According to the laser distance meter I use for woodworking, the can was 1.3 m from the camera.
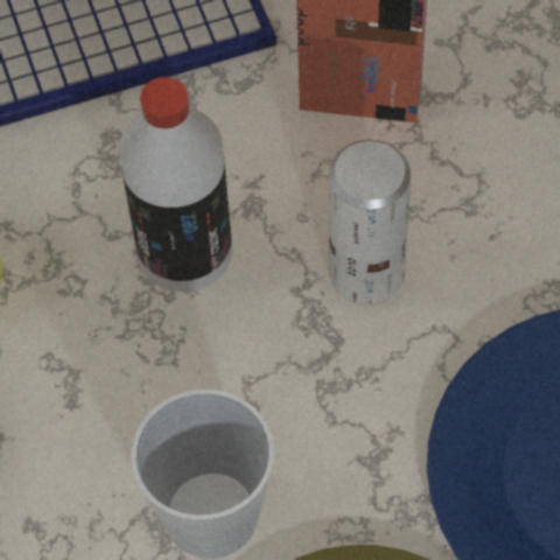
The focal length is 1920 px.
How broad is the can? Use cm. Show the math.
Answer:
Distance from the camera = 130.0 cm (given)
Edges: (329, 222), (407, 222)
Span in pixels = 407 - 329 = 78 px
Real span = distance from the camera * span in pixels / focal length = 130.0 * 78 / 1920 = 5.3 cm
